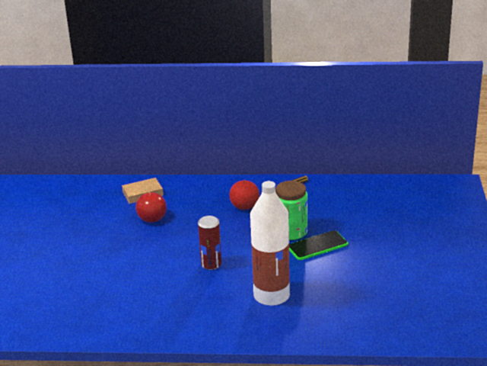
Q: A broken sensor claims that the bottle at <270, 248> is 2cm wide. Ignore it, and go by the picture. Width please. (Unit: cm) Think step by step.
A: Distance from the camera ~ 218.1 cm
Edges: (252, 243), (288, 242)
Span in pixels = sqrt((288 - 252)**2 + (243 - 242)**2) = 36 px
Focal length ~ 940 px
True span = distance from the camera * span in pixels / focal length = 218.1 * 36 / 940 = 8.4 cm
